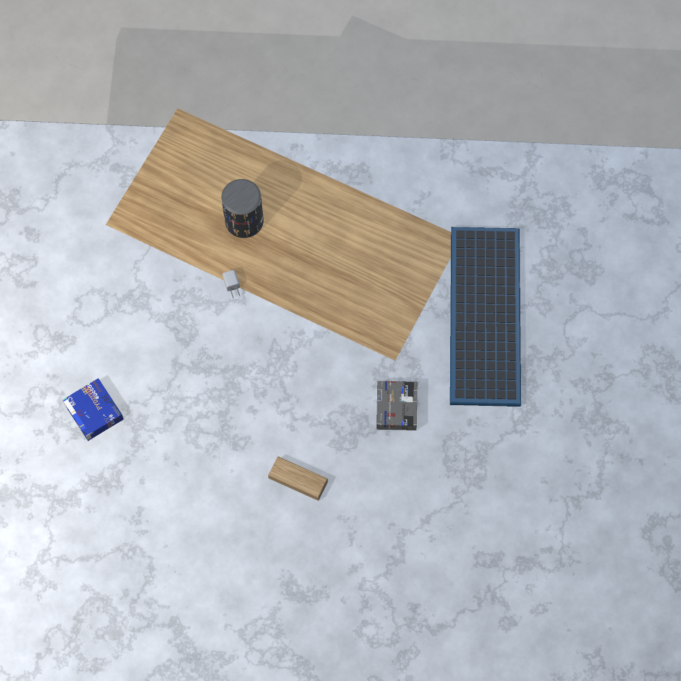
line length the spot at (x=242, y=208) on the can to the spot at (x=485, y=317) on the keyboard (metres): 0.49
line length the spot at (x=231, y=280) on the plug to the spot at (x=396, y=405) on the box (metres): 0.4
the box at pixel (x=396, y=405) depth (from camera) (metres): 3.36
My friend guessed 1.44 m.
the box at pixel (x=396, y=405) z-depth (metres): 3.36
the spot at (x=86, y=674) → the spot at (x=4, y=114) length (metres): 1.63
